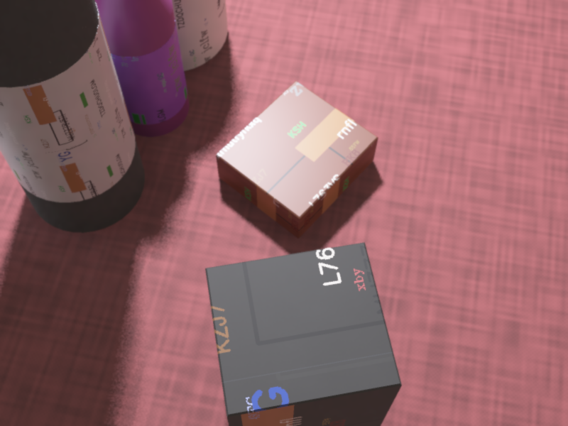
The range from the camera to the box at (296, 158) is 481 mm.
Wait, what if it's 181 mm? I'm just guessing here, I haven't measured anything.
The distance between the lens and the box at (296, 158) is 481 mm.
